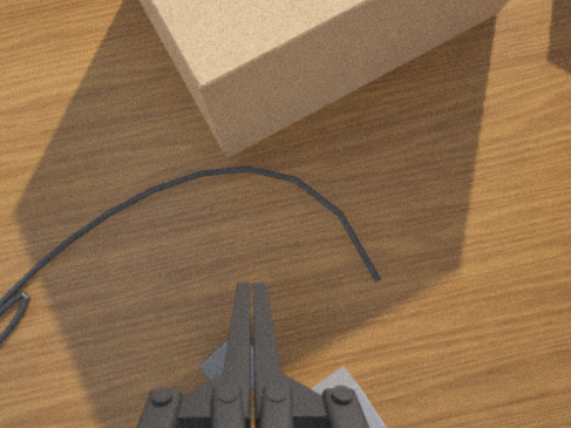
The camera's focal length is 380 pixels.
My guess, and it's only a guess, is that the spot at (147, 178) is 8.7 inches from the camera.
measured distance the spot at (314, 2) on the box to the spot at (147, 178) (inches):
5.4
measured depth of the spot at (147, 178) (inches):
8.8
